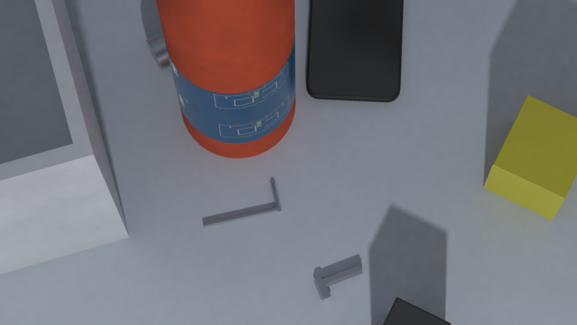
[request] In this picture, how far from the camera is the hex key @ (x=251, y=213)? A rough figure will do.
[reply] The hex key @ (x=251, y=213) sits about 48 in away.
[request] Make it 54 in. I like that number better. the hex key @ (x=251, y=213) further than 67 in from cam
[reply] no
